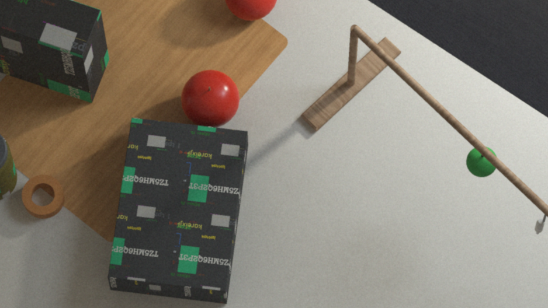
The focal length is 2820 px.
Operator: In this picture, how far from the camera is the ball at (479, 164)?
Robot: 3.56 m
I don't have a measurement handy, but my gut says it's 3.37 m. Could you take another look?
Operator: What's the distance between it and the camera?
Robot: 3.56 m
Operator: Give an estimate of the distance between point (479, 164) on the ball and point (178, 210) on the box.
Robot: 0.41 m
